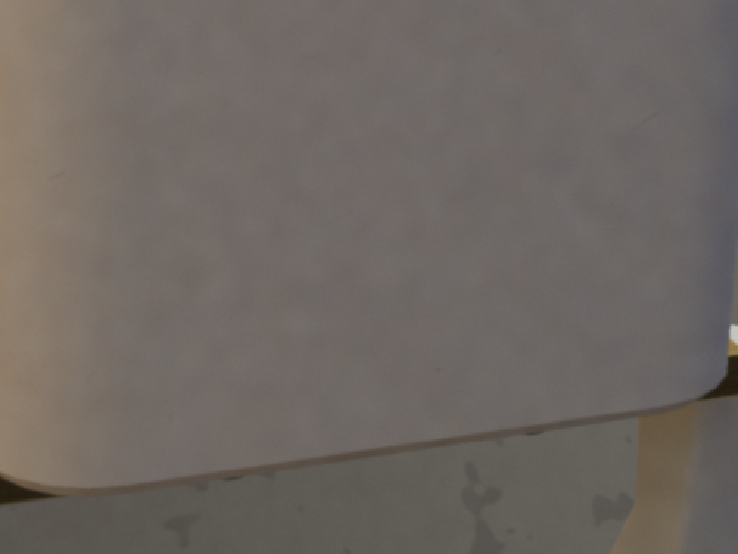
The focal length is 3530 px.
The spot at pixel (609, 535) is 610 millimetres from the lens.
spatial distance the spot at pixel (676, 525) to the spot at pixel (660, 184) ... 65 millimetres
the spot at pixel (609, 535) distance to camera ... 610 millimetres
